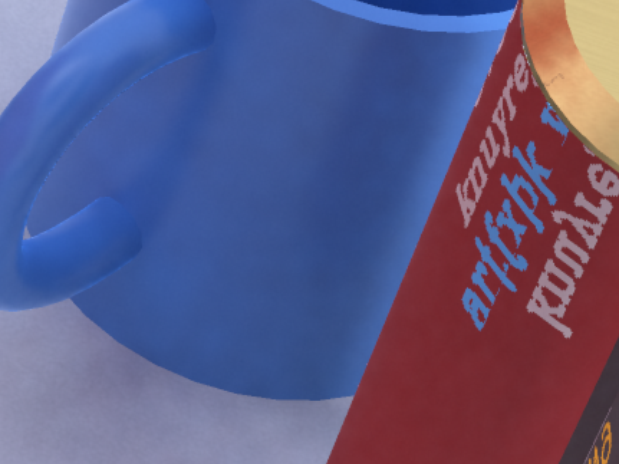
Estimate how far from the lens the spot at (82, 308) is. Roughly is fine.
roughly 27in

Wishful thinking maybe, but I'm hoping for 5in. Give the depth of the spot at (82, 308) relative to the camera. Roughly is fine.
roughly 27in

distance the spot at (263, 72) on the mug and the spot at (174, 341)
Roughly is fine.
roughly 2in

